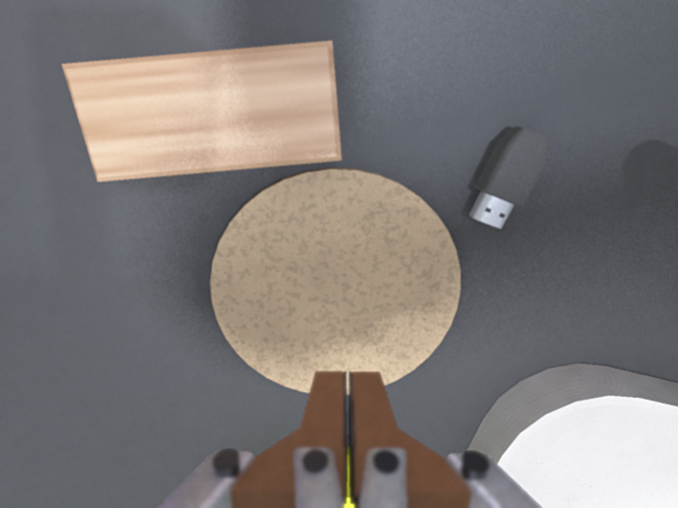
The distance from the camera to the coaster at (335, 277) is 137 millimeters.
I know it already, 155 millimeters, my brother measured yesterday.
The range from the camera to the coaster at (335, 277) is 155 millimeters.
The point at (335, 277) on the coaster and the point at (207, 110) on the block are 76 millimeters apart.
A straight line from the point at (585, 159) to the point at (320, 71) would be 105 millimeters long.
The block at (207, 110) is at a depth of 118 millimeters.
